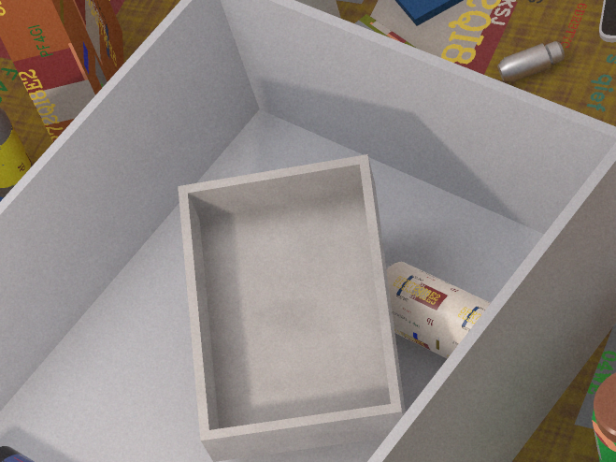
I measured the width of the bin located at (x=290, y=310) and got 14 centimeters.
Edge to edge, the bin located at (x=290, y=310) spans 14 centimeters.
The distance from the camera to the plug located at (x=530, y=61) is 150 centimeters.
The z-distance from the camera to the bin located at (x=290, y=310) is 139 centimeters.
